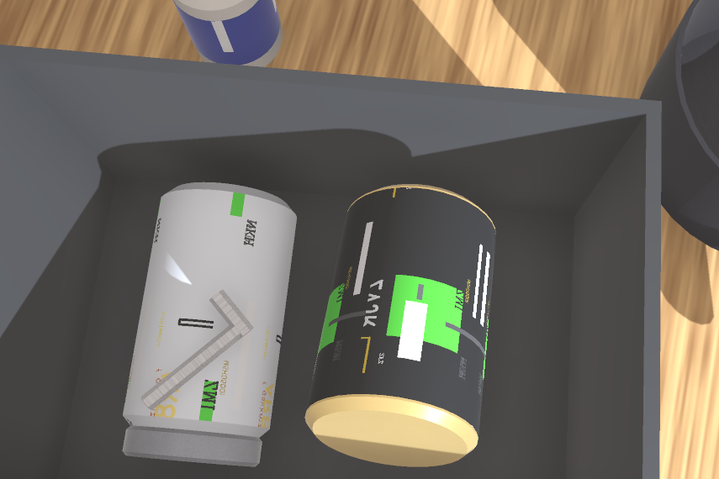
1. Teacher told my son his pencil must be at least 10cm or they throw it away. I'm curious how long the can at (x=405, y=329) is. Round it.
That's around 12cm.
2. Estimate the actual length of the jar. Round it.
It's about 14cm long.
